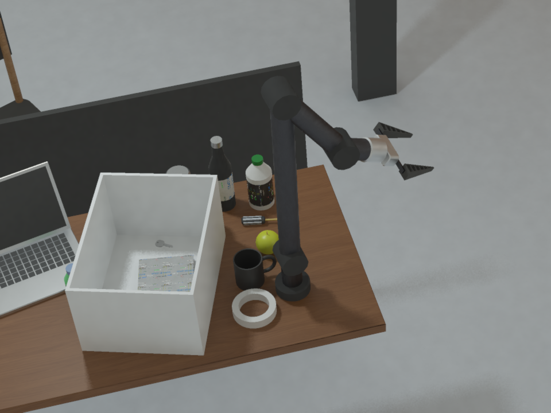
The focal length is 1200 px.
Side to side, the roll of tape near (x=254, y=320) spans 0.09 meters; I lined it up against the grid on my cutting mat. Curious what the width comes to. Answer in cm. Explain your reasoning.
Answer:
Physical size ≈ 9.0 cm, as given
No estimate is needed, so the answer is 9.0 cm.
